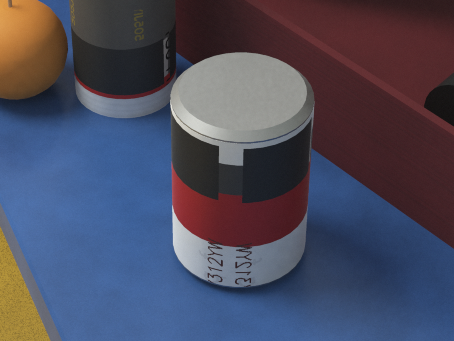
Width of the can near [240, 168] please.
7.3 centimeters
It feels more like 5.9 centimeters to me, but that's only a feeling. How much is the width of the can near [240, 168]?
7.3 centimeters
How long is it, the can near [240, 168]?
12.6 centimeters
